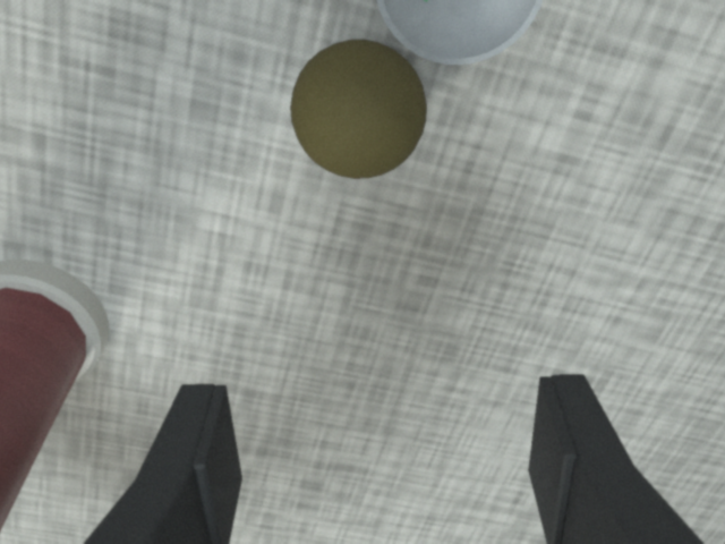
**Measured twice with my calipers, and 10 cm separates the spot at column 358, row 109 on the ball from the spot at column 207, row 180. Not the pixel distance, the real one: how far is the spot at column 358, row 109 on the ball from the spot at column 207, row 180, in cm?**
10 cm

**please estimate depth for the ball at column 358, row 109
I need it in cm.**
about 24.6 cm

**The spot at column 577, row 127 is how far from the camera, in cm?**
about 30.2 cm

